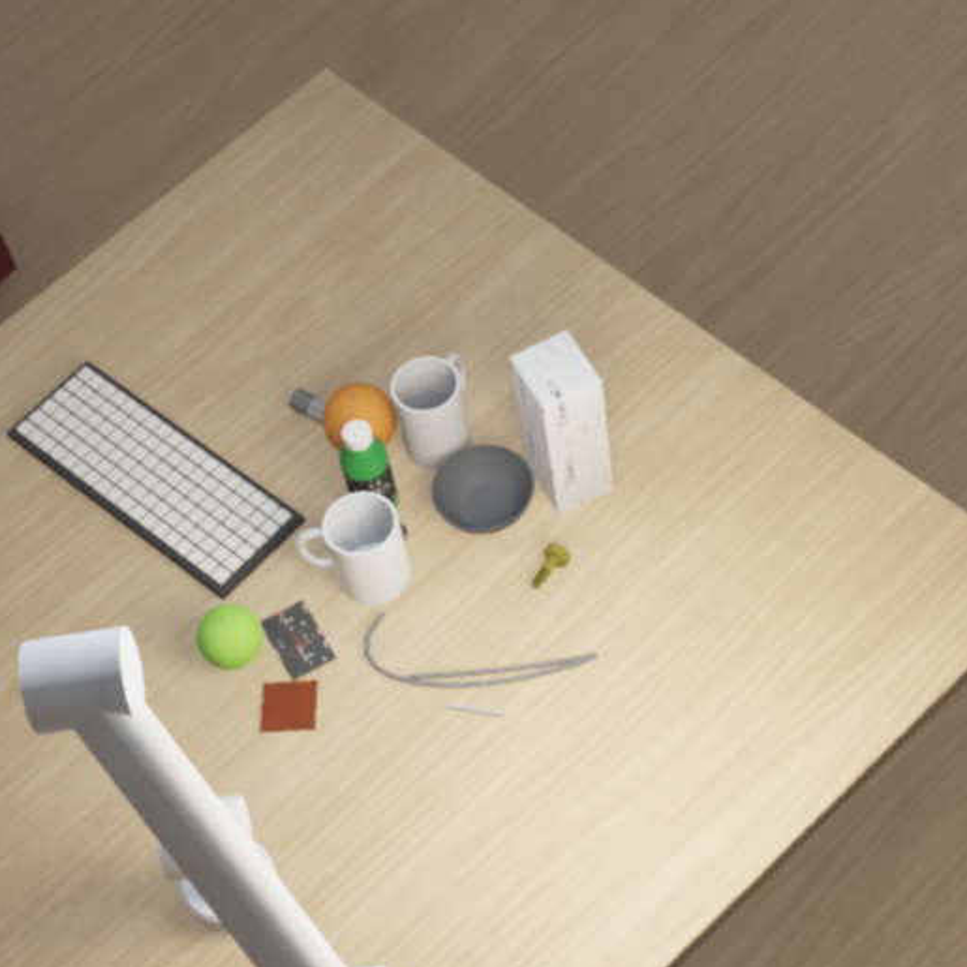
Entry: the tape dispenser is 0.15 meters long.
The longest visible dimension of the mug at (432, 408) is 0.12 meters.
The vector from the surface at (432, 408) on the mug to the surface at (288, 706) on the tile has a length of 0.39 meters.
